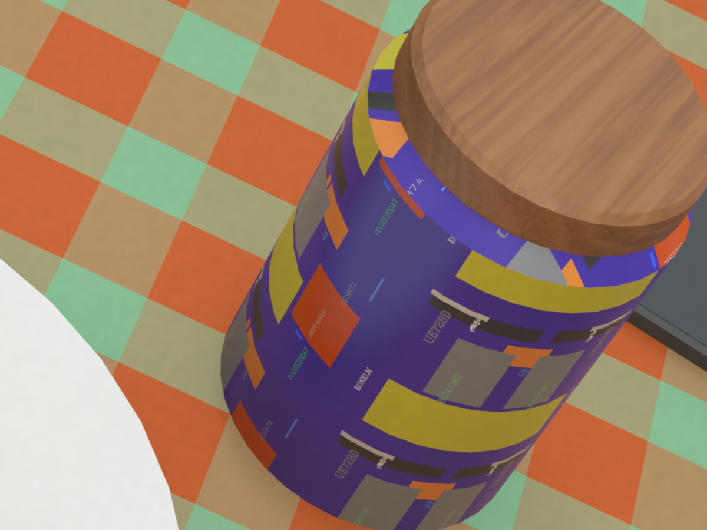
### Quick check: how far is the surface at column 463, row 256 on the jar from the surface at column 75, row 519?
Roughly 11.4cm in a straight line.

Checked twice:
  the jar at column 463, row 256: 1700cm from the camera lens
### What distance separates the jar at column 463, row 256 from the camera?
Roughly 52.8cm. The 1700cm figure must have the wrong number or unit.

